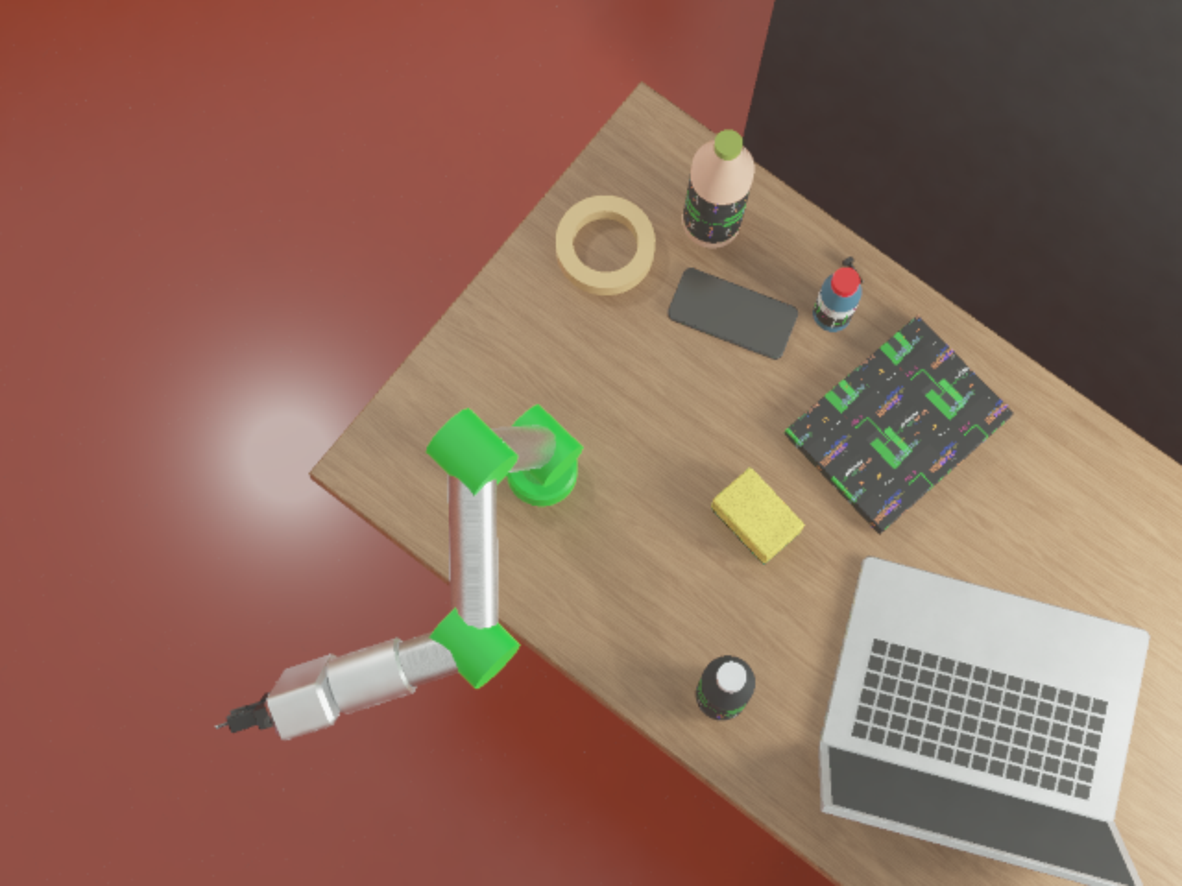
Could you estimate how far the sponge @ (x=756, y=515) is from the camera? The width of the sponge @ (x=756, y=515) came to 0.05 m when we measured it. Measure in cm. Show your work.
Physical size = 5.0 cm (as stated)
Edge pixels: (737, 534), (777, 496)
Apparent size = √((777 - 737)² + (534 - 496)²) = 55 px
Focal length ≈ 2010 px
Distance from the camera = focal length · physical size / apparent size = 2010 · 5.0 / 55 = 182.7 cm
